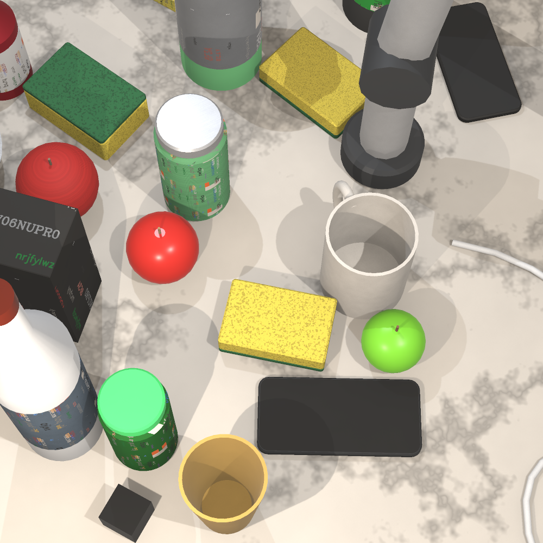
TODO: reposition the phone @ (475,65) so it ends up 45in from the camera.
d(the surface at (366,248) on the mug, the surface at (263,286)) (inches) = 4.7
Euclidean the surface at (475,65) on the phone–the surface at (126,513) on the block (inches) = 23.6
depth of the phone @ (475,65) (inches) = 46.9
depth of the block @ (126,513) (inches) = 38
